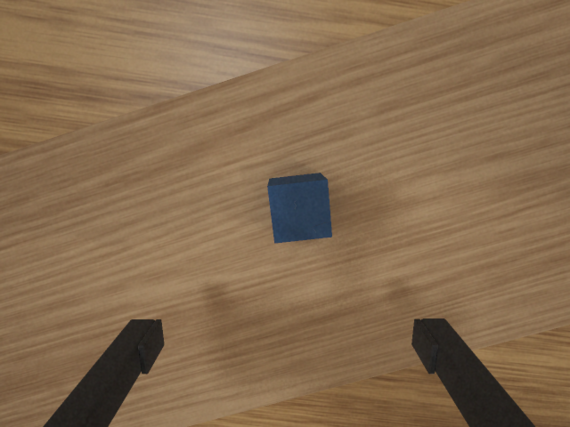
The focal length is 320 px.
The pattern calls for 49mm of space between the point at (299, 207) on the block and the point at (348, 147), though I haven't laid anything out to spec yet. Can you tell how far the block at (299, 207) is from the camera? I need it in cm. 16.4 cm
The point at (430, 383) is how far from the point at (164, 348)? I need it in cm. 18.9 cm
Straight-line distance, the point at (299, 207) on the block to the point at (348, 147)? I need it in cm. 5.2 cm
